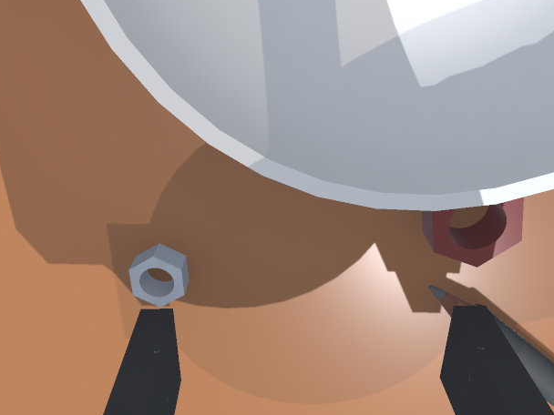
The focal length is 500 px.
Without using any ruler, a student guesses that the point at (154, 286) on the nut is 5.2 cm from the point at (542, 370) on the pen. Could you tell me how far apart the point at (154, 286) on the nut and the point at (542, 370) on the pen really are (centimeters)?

10.2 cm

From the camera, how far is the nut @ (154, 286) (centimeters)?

12.7 cm

